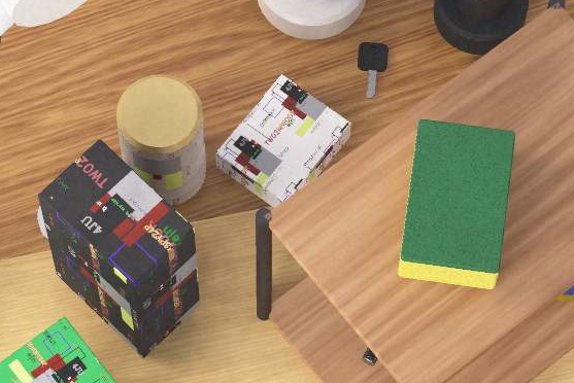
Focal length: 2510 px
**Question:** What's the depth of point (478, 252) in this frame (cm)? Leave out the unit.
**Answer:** 173

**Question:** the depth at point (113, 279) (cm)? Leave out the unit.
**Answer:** 184

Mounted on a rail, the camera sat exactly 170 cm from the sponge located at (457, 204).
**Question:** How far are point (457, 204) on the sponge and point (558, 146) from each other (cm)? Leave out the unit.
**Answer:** 10

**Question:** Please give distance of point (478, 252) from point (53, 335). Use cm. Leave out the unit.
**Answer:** 30

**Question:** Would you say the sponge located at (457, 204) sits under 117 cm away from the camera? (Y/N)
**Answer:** N

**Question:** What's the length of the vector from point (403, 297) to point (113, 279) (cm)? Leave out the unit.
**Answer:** 22

